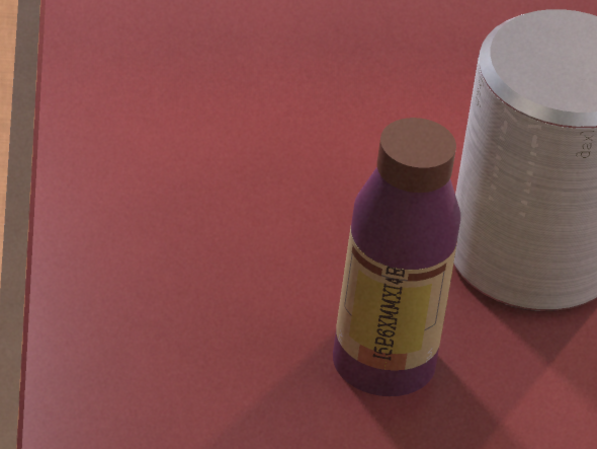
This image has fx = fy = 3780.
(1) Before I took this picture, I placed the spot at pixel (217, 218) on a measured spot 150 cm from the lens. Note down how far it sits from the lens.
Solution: 150 cm
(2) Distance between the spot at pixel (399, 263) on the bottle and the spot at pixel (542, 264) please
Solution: 9 cm
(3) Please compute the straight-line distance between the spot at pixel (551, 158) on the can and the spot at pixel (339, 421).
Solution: 13 cm
